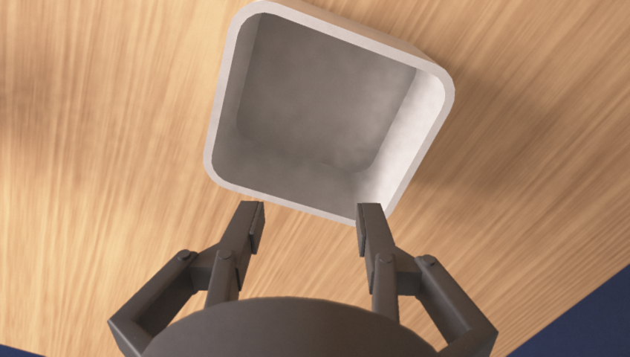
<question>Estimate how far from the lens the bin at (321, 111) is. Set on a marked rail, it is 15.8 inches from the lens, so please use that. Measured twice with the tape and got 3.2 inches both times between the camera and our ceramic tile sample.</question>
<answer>15.8 inches</answer>
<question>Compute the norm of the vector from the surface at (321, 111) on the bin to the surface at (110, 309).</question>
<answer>20.3 inches</answer>
